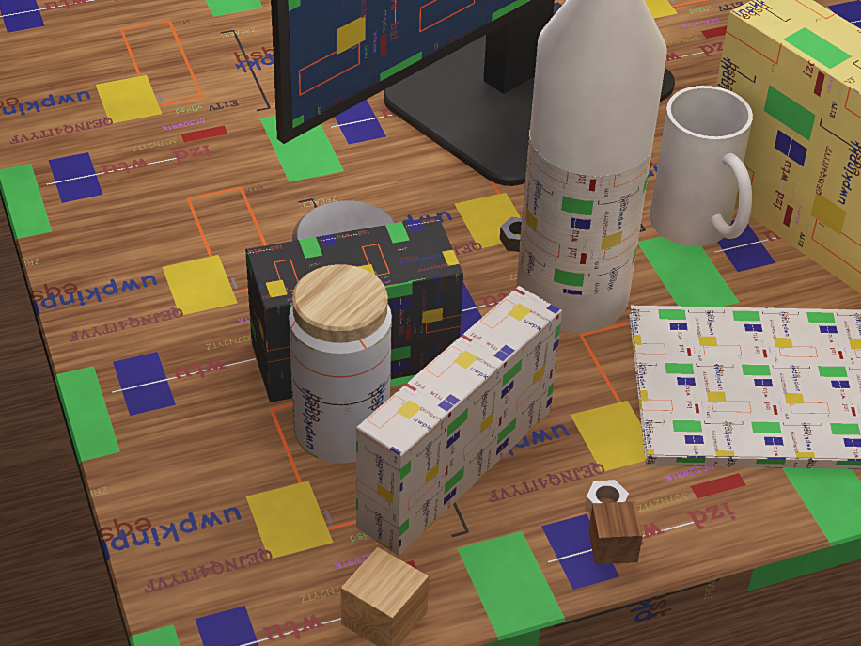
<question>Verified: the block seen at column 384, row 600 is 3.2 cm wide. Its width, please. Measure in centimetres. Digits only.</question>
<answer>3.2</answer>
